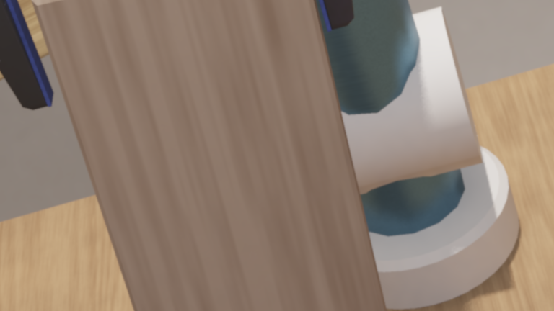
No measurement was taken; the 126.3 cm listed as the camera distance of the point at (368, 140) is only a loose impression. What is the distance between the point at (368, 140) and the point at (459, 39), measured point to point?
144.9 cm.
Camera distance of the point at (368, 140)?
75 cm.
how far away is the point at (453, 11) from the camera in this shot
223.4 cm.
